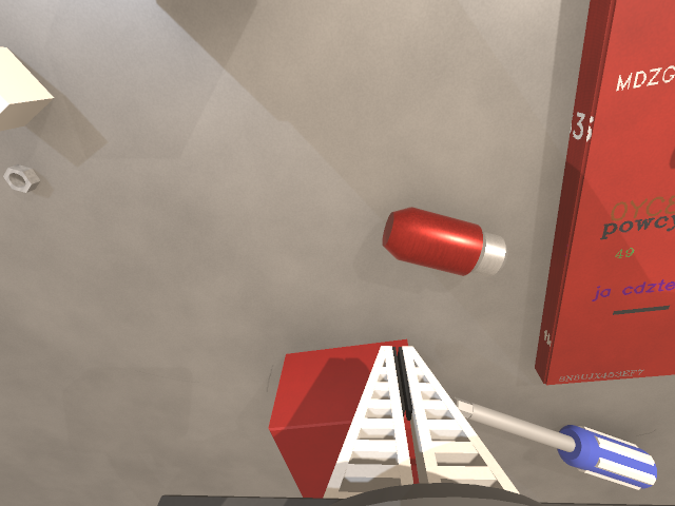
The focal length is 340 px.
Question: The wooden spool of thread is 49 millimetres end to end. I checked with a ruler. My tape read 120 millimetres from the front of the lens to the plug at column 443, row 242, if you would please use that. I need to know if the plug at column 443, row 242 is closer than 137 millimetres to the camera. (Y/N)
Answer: Y

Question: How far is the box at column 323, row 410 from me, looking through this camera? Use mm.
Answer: 144 millimetres

